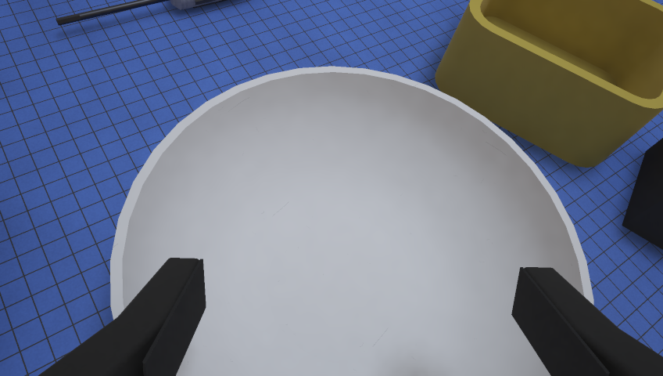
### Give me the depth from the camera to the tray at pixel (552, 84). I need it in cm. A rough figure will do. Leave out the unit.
20

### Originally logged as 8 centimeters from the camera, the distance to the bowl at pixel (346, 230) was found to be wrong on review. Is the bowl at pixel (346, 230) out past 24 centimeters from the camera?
No.

